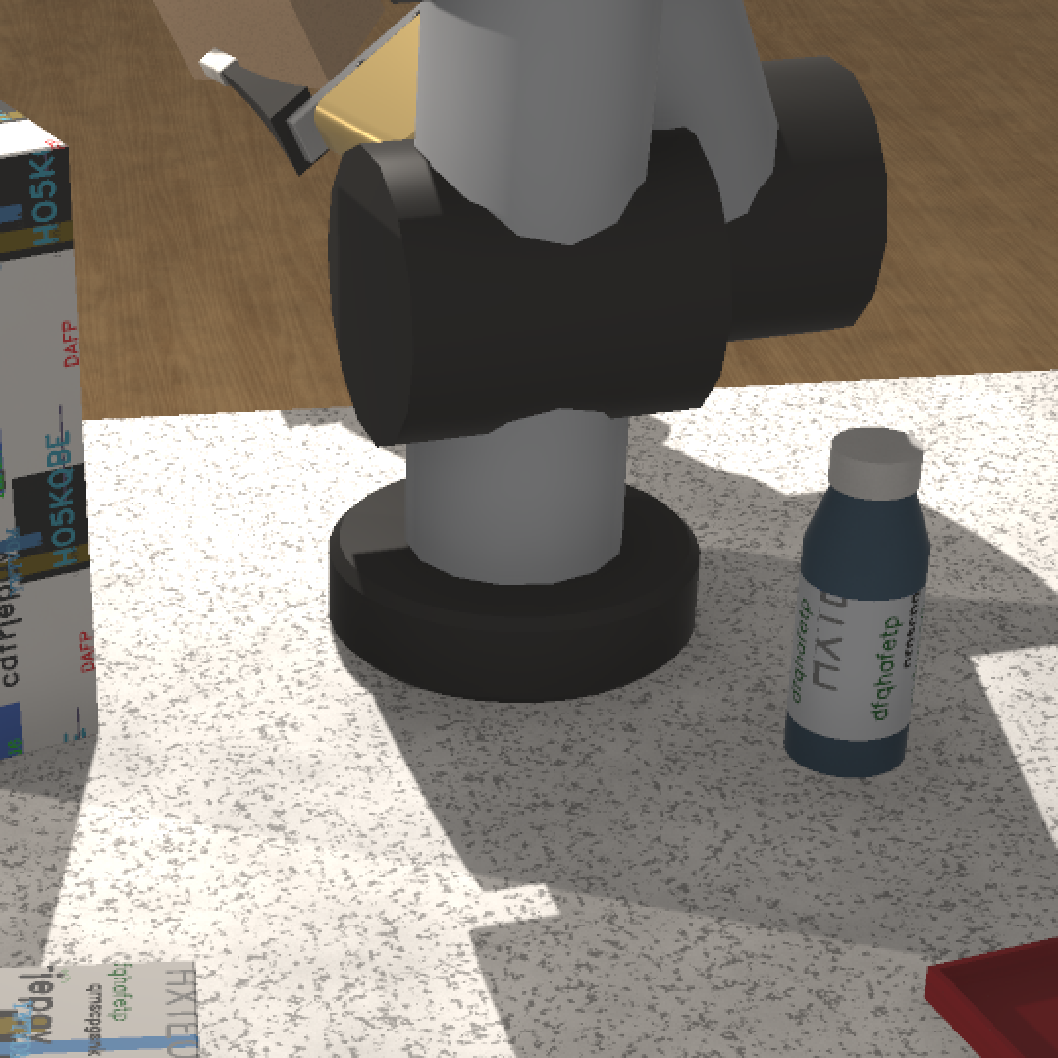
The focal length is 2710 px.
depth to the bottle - 90.2 centimetres.
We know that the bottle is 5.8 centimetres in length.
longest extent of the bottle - 5.8 centimetres.
